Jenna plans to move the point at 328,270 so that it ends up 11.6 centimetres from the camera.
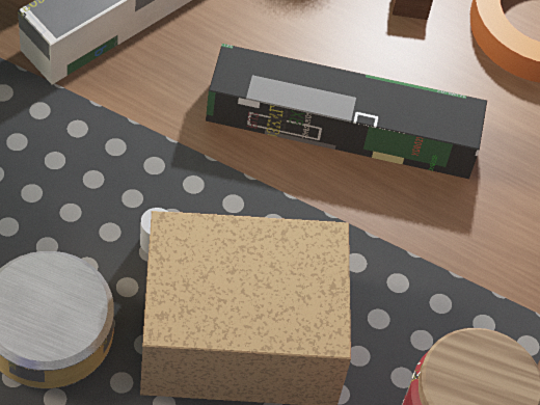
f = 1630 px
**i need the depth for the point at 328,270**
101.7 centimetres

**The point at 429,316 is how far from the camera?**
108.6 centimetres

